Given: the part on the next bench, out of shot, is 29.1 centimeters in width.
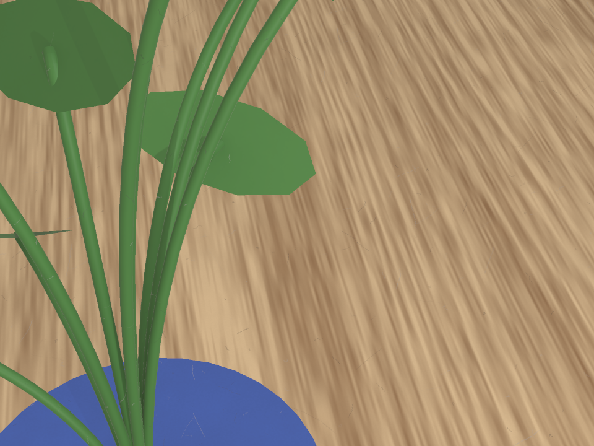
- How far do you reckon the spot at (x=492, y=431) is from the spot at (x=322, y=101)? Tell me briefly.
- Looks like 33.8 centimeters.
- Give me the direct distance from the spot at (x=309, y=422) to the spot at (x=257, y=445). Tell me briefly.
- approx 16.5 centimeters
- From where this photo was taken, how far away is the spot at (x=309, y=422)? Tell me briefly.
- Roughly 54.5 centimeters.
